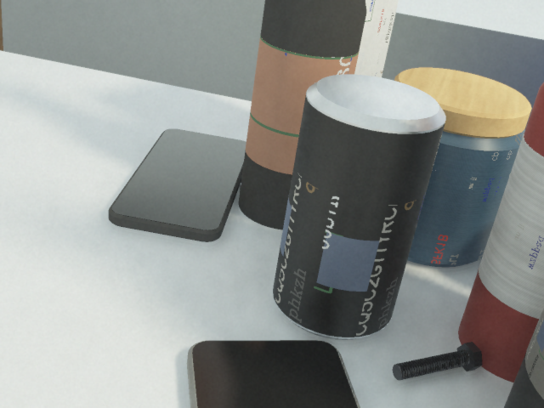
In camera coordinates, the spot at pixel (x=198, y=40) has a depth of 347.8 centimeters.
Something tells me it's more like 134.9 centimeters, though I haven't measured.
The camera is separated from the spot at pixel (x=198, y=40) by 347.8 centimeters.
